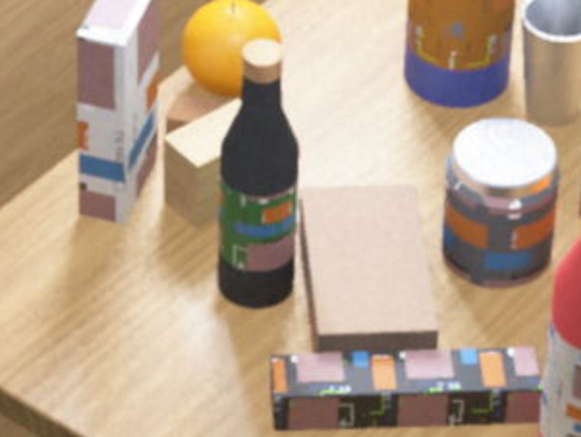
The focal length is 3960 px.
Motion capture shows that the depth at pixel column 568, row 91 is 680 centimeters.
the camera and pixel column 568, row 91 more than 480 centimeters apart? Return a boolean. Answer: true
